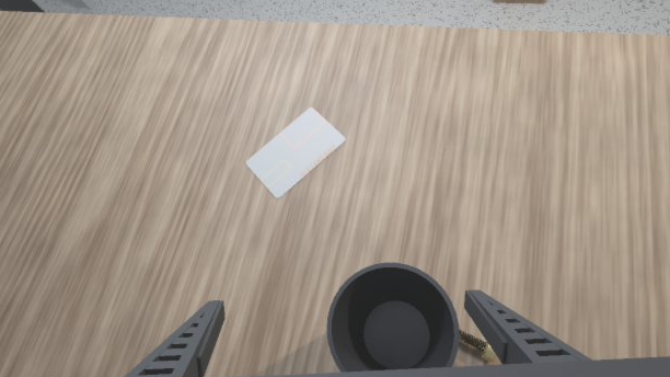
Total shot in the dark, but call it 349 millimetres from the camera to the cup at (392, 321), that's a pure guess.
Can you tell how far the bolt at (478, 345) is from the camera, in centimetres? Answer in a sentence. I'd say 29.5 centimetres.
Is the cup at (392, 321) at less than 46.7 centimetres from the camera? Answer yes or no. yes
